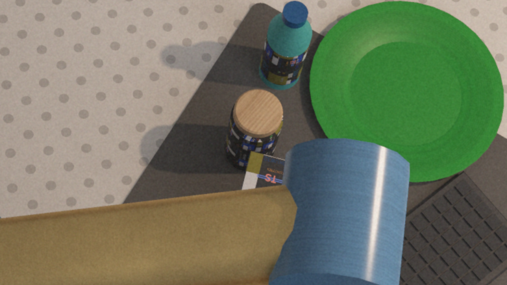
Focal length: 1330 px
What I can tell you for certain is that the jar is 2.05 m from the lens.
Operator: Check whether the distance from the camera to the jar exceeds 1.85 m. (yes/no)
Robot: Yes
